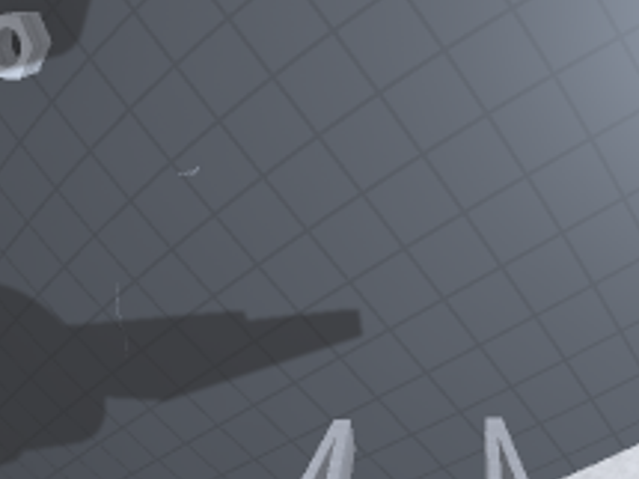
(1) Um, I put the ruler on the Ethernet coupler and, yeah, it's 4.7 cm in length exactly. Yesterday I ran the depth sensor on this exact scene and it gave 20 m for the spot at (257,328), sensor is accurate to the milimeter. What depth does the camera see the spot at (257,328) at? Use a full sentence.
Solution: I think there's been a mix-up: it looks like 20.3 cm, not 20 m.
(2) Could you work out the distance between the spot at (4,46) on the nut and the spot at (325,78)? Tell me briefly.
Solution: roughly 10.7 cm
